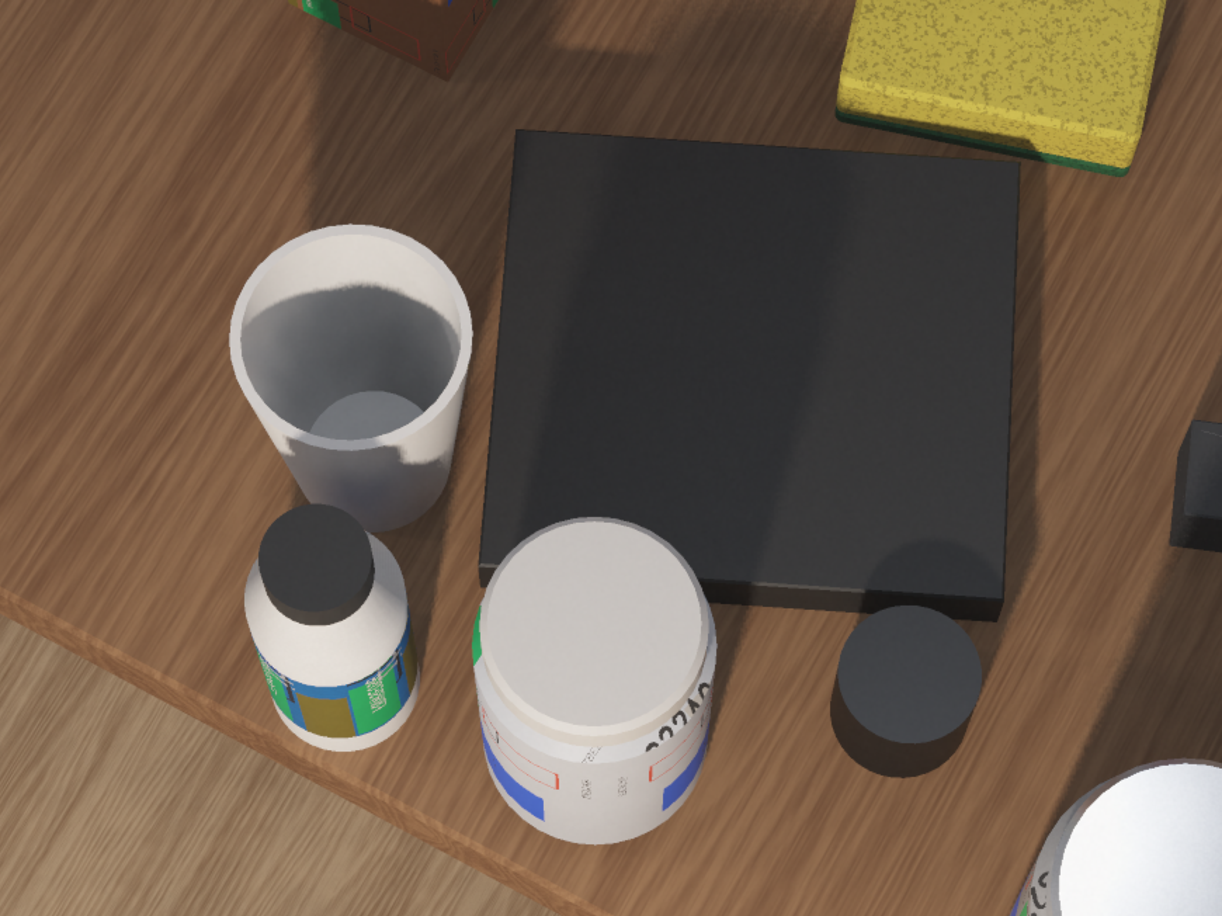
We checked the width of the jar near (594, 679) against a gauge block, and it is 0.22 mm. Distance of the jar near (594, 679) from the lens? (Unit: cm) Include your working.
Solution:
0.22 mm can't be right, so I'll go by the picture.
Real span ~ 6.3 cm
Edge pixels: (475, 680), (712, 680)
Span in the image = 712 - 475 = 237 px
Focal length ~ 3590 px
Distance = focal length * real span / span in the image = 3590 * 6.3 / 237 = 95.4 cm
